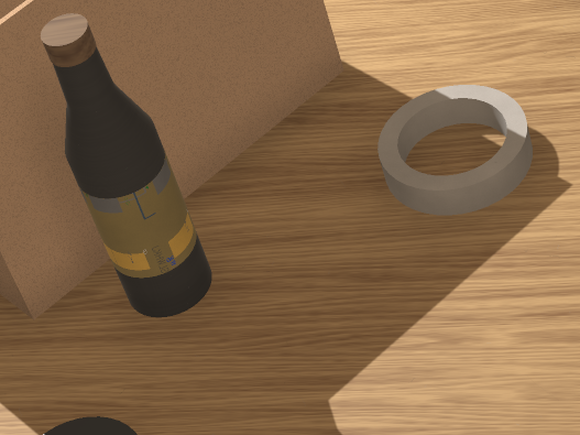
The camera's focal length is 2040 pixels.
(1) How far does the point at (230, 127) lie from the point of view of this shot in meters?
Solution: 1.45
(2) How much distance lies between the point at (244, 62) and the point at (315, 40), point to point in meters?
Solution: 0.07
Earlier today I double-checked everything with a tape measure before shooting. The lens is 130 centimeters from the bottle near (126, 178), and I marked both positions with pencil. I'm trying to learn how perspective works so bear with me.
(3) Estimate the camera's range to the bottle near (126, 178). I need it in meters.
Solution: 1.3
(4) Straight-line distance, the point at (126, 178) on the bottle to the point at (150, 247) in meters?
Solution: 0.06
